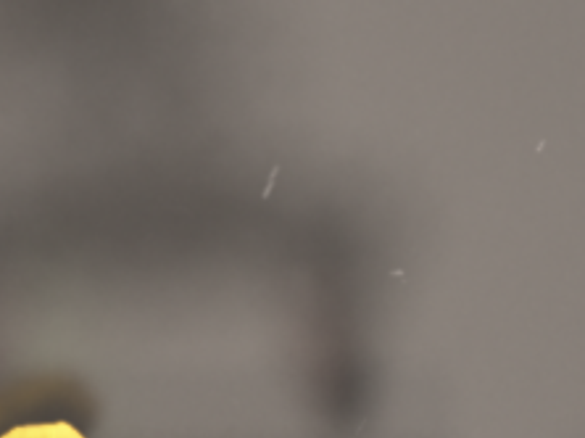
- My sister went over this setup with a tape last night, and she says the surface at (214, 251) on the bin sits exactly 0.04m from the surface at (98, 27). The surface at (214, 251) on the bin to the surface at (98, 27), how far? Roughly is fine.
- Straight line: 0.04m.
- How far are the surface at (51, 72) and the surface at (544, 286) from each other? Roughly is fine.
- I get 0.09m.
